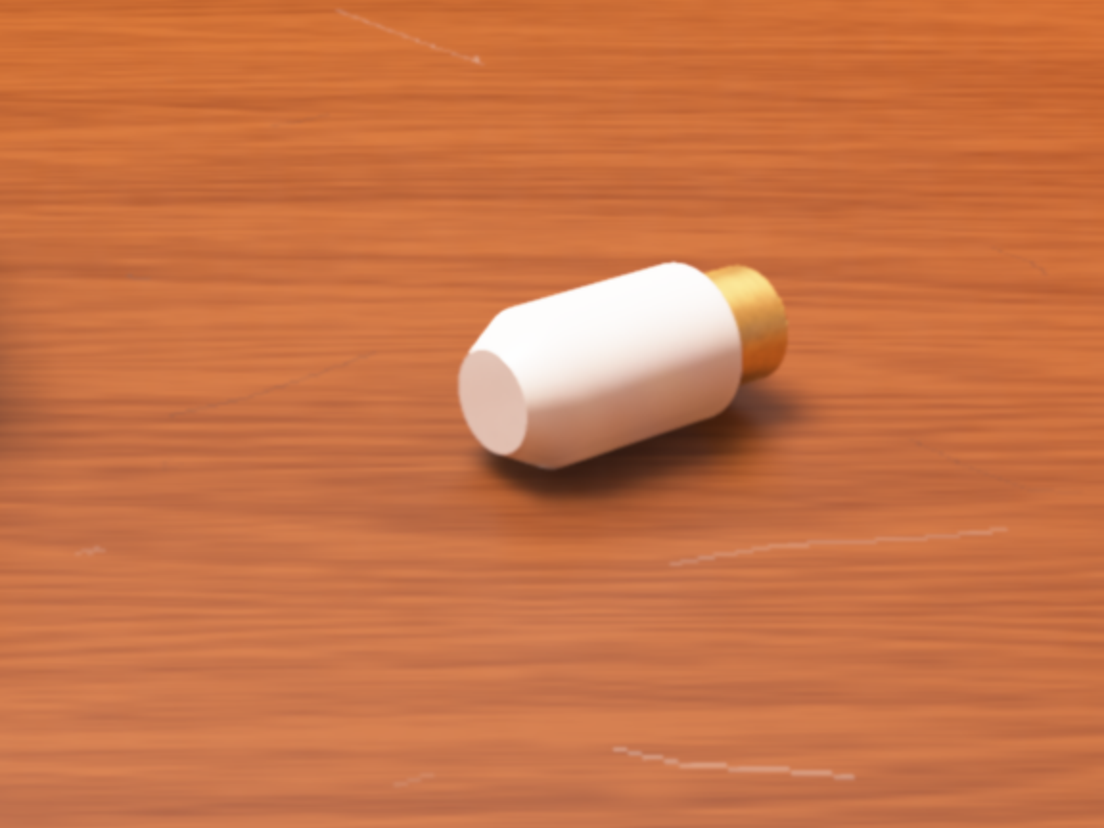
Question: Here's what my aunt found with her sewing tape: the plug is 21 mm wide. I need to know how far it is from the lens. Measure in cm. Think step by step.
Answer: Physical size = 2.1 cm, as given
Opposite edges: (598, 284), (648, 435)
Apparent size = sqrt((648 - 598)^2 + (435 - 284)^2) = 159 px
Focal length ≈ 2230 px
Distance from the camera = focal length * physical size / apparent size = 2230 * 2.1 / 159 = 29.5 cm
